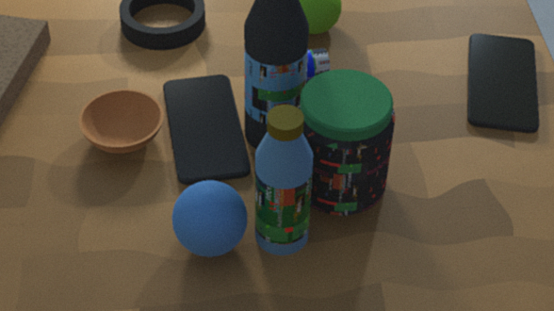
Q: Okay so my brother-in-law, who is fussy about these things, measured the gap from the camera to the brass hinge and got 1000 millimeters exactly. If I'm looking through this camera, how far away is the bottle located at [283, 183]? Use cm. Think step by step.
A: Real span ≈ 4.7 cm
Edges: (255, 179), (310, 180)
Span in the image = sqrt((310 - 255)^2 + (180 - 179)^2) = 55 px
Focal length ≈ 950 px
Distance from the camera = focal length * real span / span in the image = 950 * 4.7 / 55 = 81.2 cm
